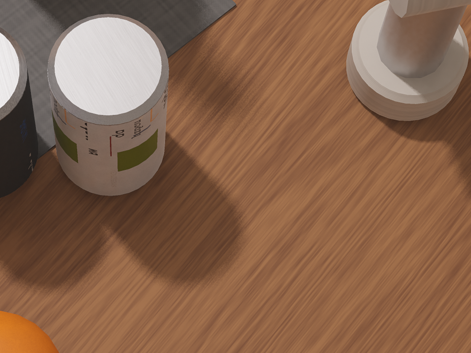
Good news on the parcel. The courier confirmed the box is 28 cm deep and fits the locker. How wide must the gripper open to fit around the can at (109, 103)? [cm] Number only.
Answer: 6.5
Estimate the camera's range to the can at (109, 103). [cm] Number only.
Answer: 88.6
